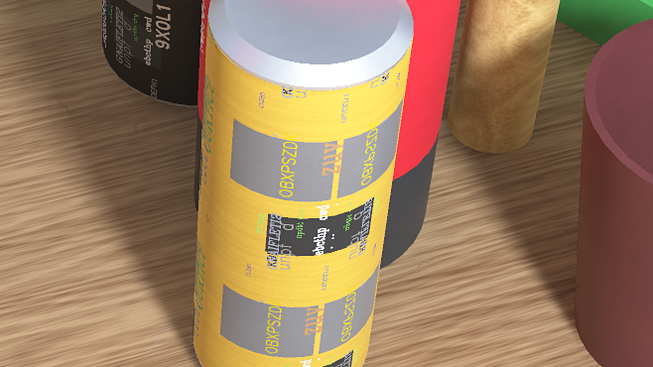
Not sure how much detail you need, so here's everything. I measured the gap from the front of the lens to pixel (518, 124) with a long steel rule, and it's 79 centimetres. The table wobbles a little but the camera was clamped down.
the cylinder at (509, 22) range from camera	75 centimetres
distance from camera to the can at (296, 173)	61.2 centimetres
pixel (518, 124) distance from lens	79 centimetres
